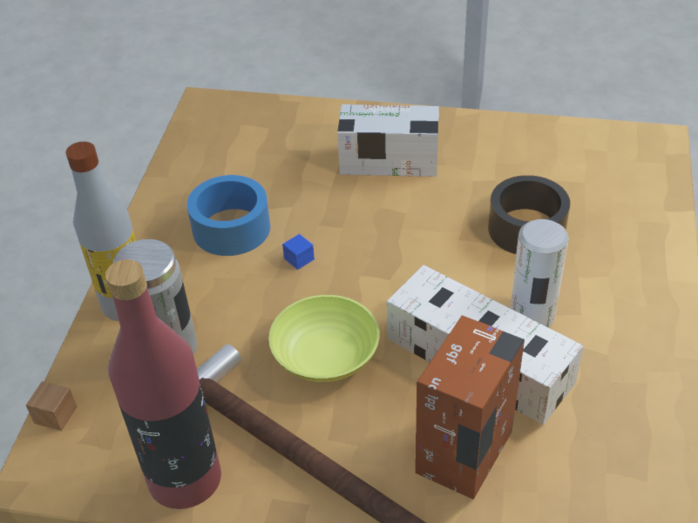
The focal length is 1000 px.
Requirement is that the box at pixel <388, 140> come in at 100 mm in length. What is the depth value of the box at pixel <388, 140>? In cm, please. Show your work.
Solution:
True size ≈ 13.0 cm
Opposite edges: (338, 139), (437, 141)
Size in the image = √((437 − 338)² + (141 − 139)²) = 99 px
Distance = focal length × true size ÷ size in the image = 1000 × 13.0 ÷ 99 = 131.3 cm
